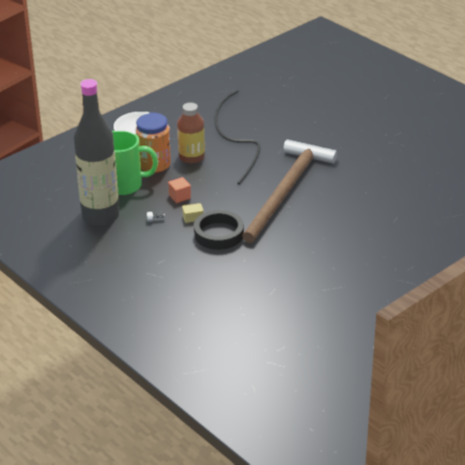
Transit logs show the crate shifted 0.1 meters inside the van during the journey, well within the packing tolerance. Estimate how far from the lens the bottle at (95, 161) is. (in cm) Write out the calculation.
Actual size ≈ 7.2 cm
Edges: (76, 154), (113, 150)
Size in the image = √((113 − 76)² + (154 − 150)²) = 37 px
Focal length ≈ 1290 px
Depth = focal length × actual size / size in the image = 1290 × 7.2 / 37 = 251.0 cm
